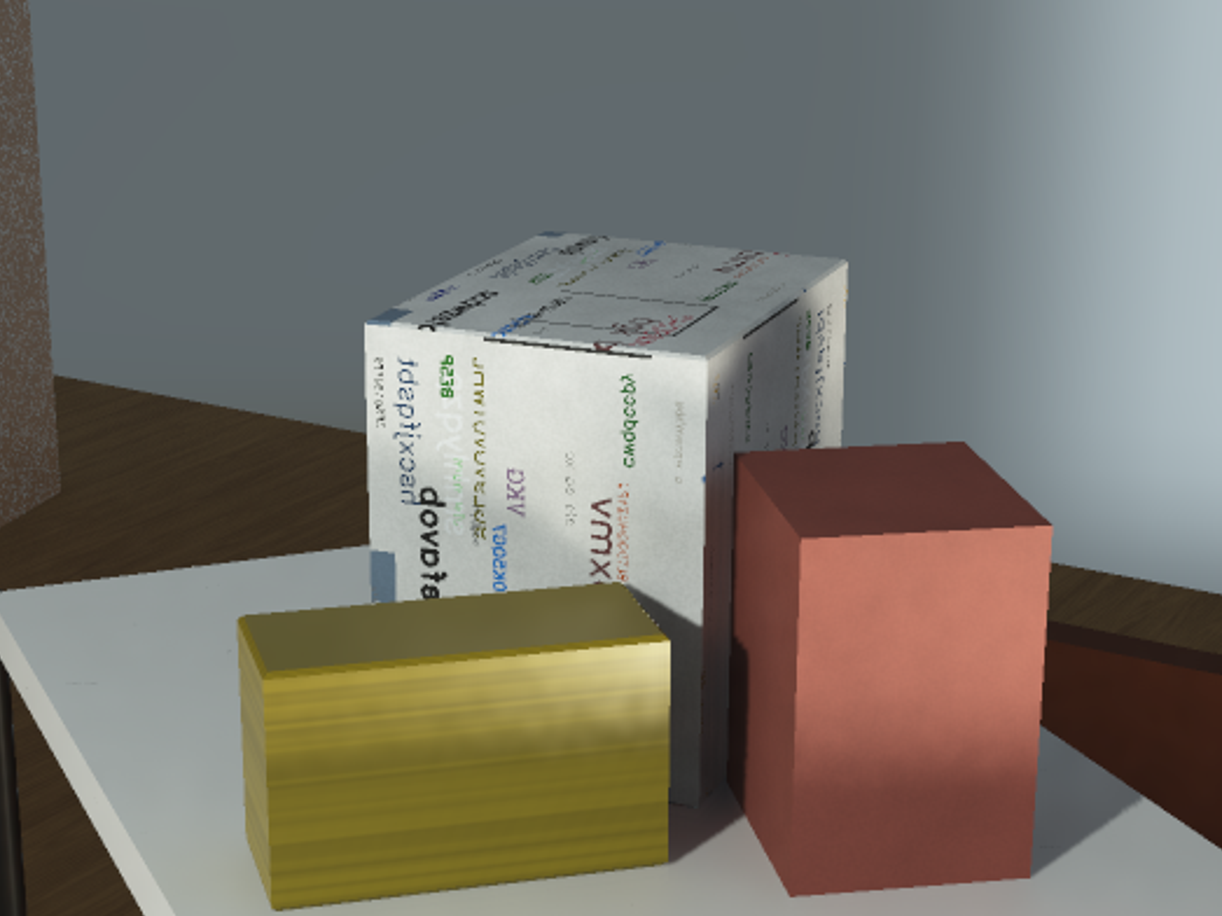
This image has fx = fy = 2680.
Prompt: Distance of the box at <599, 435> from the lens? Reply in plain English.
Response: The z-distance from the camera to the box at <599, 435> is 54.6 centimeters.

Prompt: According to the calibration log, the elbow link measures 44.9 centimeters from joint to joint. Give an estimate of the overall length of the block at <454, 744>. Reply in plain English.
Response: Along its longest axis, the block at <454, 744> measures 8.4 centimeters.

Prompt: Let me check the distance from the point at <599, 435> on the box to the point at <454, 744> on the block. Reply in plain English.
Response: The segment joining the point at <599, 435> on the box and the point at <454, 744> on the block has a length of 7.3 centimeters.

